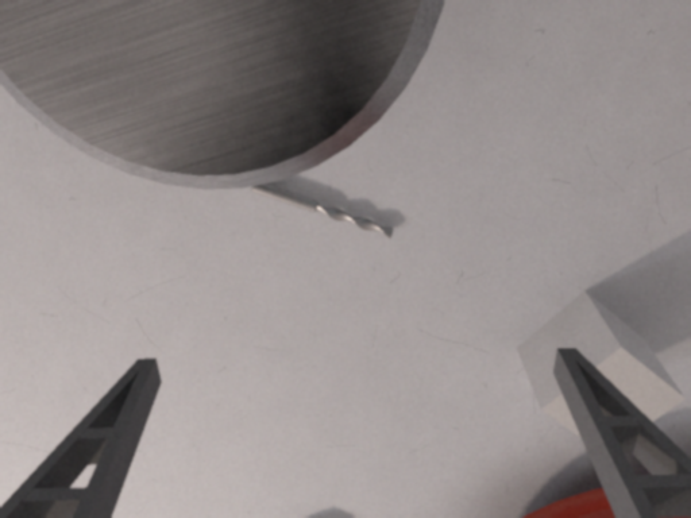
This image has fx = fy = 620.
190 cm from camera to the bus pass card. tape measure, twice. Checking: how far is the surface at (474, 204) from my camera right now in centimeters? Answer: 22.1 cm, roughly.
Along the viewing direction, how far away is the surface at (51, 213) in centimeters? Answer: About 22.3 cm from the camera.
